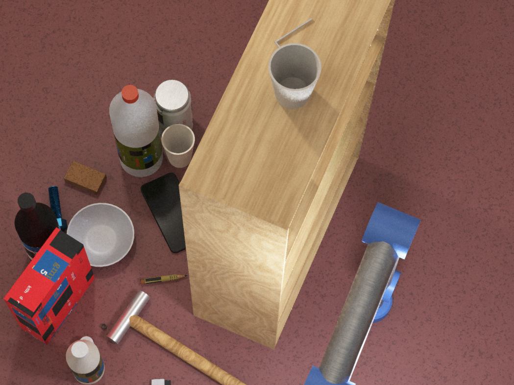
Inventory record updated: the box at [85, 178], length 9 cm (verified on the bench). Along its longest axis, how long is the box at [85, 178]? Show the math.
Physical size ≈ 9.0 cm, as given
So the length is 9.0 cm.
